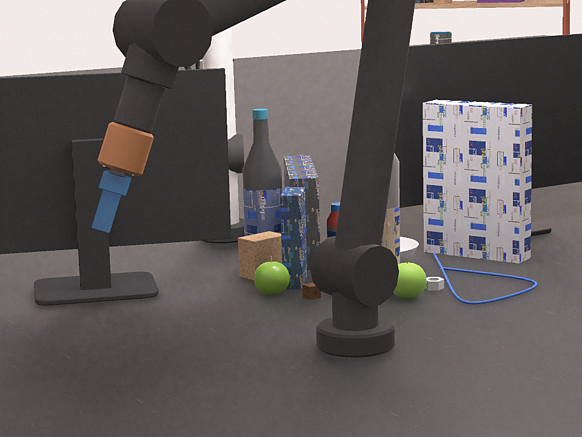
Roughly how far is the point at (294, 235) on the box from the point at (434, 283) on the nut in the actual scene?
They're about 0.27 meters apart.
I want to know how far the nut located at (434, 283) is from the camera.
About 2.42 meters from the camera.
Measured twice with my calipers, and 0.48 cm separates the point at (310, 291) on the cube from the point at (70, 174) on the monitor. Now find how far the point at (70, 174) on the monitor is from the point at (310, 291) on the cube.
That 0.48 cm doesn't fit this picture. I'd estimate 0.48 meters.
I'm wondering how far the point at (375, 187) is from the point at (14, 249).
My estimate is 0.75 meters.
